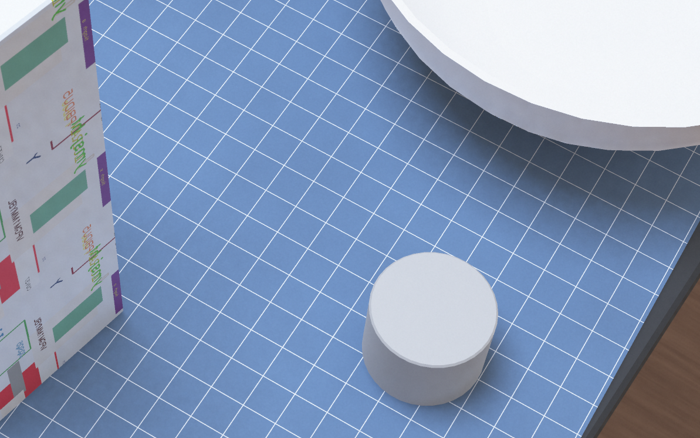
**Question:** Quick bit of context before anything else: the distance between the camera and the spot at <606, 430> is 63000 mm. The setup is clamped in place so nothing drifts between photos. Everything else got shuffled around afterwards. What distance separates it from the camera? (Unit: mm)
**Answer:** Roughly 1275 mm. The 63000 mm figure must have the wrong number or unit.

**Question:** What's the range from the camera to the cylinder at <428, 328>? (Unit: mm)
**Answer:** 509 mm

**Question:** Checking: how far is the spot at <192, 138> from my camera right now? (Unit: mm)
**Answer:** 575 mm

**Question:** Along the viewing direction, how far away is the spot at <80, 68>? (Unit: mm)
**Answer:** 412 mm

